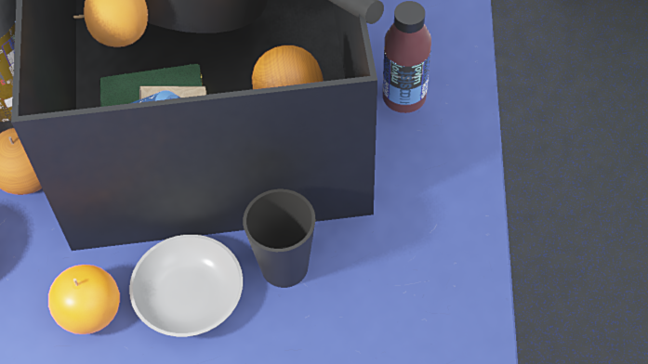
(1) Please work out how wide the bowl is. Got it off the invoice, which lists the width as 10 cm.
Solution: That's given as 10 cm.
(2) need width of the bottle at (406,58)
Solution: 4.3 cm
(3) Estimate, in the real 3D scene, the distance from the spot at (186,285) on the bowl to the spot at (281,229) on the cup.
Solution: I get 10 cm.
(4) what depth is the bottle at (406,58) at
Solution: That's 100.3 cm.
